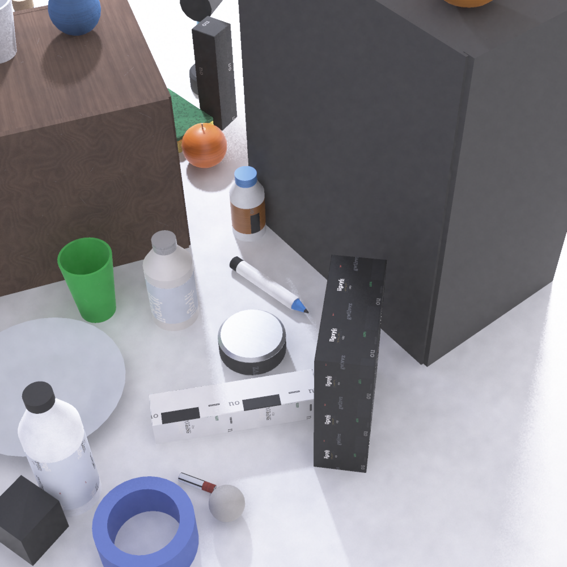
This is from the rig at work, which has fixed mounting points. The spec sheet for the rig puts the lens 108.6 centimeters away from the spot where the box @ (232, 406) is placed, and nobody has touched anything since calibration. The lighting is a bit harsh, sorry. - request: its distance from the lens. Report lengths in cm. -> 108.6 centimeters
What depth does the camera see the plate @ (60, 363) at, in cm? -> around 117.8 centimeters
